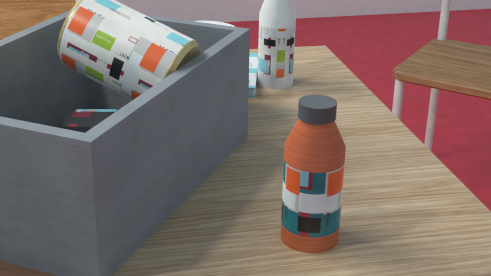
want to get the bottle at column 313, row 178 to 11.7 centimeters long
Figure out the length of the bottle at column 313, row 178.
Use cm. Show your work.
Distance ≈ 64.2 cm
Endpoints: (309, 252), (317, 94)
Size in pixels = √((317 - 309)² + (252 - 94)²) = 158 px
Focal length ≈ 800 px
Real size = distance · size in pixels / focal length = 64.2 · 158 / 800 = 12.7 cm
